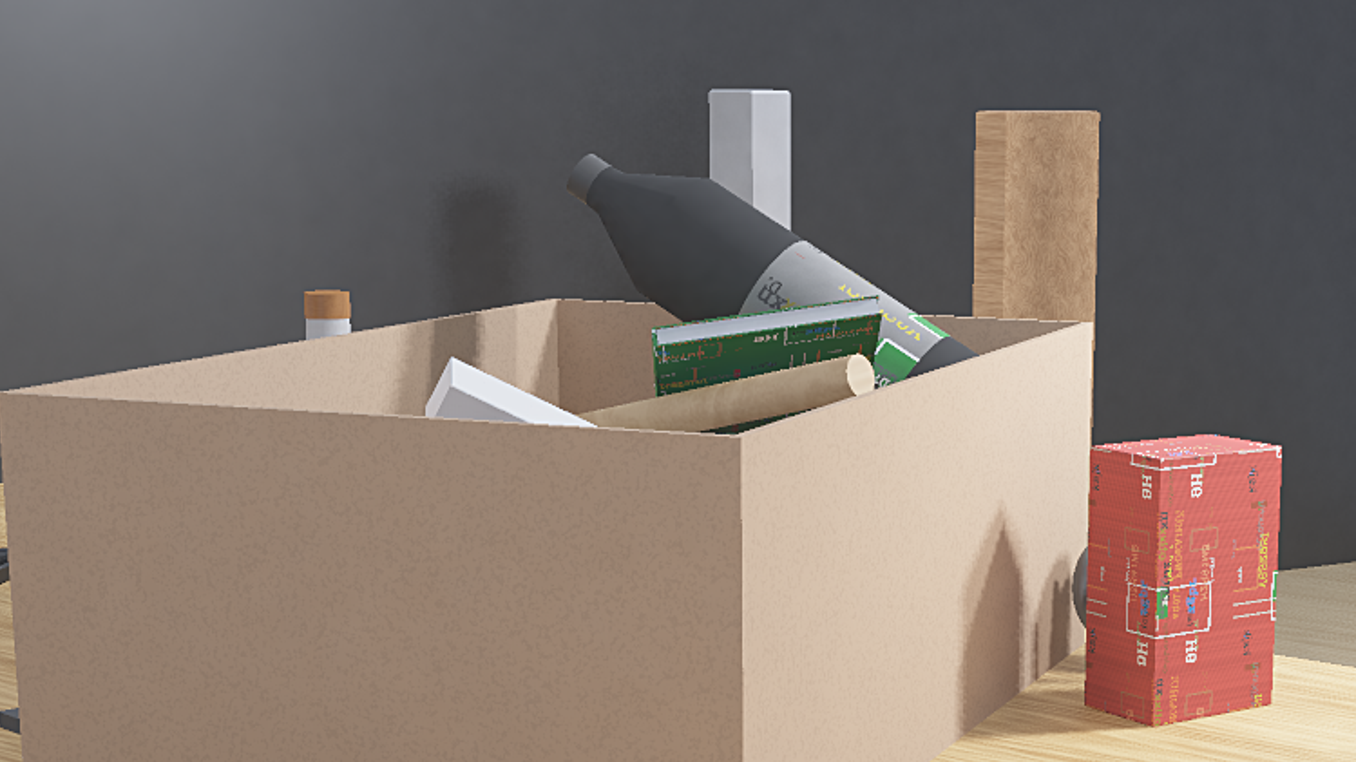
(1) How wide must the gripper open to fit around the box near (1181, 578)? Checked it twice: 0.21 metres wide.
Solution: 0.21 metres.
